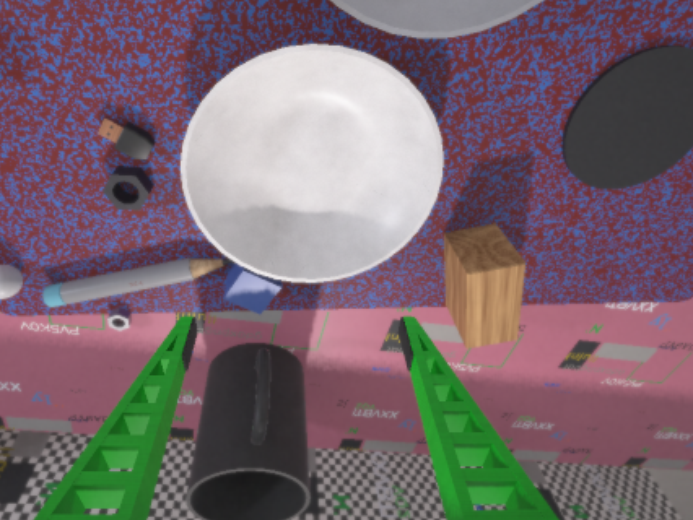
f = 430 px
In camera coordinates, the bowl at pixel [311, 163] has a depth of 279 mm.
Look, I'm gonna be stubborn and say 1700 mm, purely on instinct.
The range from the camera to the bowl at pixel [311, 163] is 279 mm.
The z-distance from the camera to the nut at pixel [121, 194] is 272 mm.
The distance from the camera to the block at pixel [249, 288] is 303 mm.
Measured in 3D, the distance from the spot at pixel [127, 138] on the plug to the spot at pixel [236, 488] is 296 mm.
